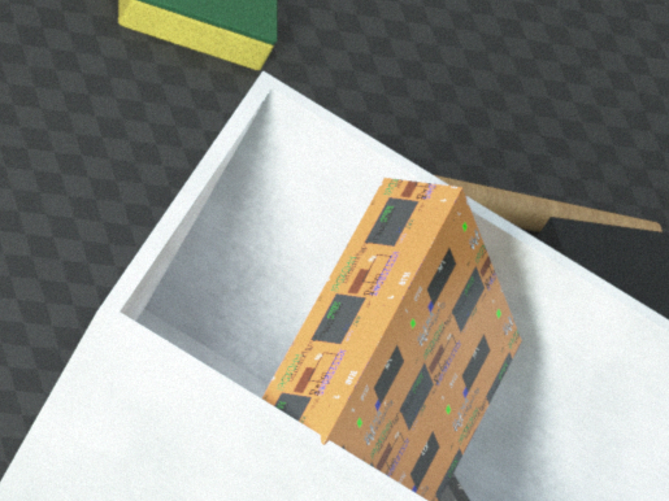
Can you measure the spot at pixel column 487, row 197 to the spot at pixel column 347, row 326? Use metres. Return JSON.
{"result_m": 0.53}
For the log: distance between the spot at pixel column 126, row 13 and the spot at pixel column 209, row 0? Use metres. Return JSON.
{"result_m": 0.06}
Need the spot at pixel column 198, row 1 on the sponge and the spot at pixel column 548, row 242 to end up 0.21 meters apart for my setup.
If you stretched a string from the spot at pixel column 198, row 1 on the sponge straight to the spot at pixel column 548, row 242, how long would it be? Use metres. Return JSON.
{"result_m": 0.31}
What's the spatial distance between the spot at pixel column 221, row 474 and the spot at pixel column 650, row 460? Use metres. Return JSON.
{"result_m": 0.38}
